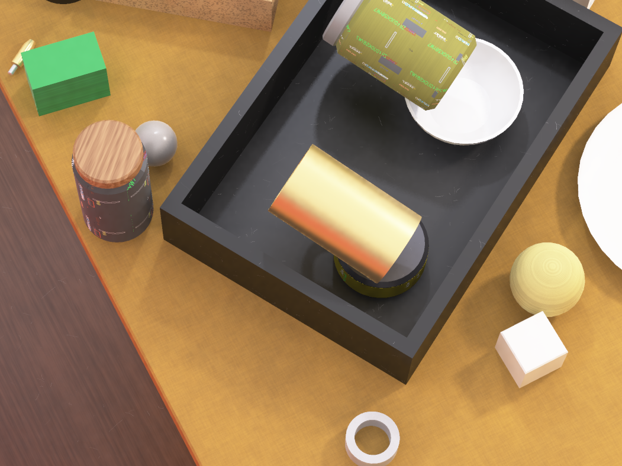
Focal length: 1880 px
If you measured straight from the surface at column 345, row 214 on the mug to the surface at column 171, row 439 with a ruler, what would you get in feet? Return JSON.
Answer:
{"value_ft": 2.8}
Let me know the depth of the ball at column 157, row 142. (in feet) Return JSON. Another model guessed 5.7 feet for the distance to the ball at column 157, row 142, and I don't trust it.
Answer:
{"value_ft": 5.6}
